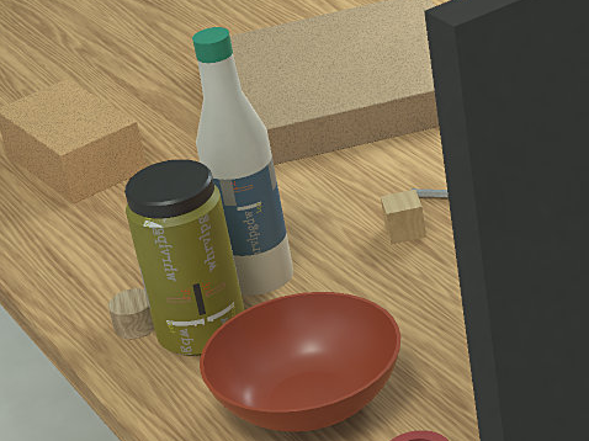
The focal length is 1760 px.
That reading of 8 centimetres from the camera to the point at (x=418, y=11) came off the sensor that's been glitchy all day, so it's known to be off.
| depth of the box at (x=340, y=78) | 174 centimetres |
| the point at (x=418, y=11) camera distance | 185 centimetres |
